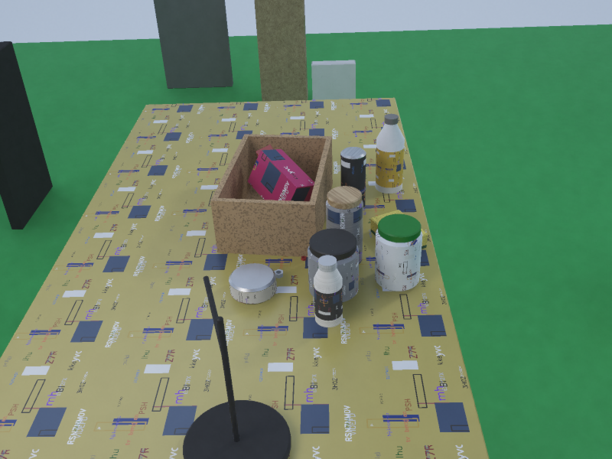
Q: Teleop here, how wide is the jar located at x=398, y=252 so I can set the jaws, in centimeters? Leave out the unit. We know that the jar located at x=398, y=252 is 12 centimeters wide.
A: 12
